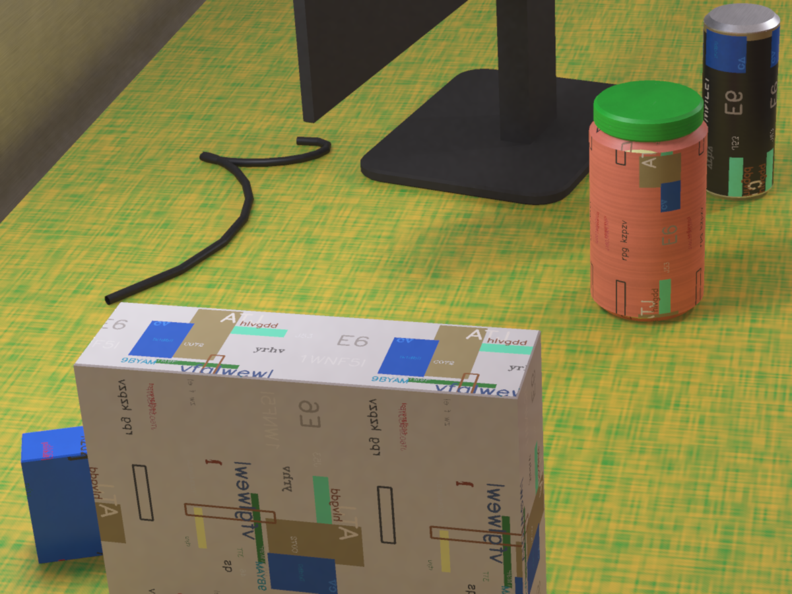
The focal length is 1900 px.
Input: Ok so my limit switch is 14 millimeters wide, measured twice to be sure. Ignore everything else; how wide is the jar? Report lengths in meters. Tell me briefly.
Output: Maybe 0.073 m.
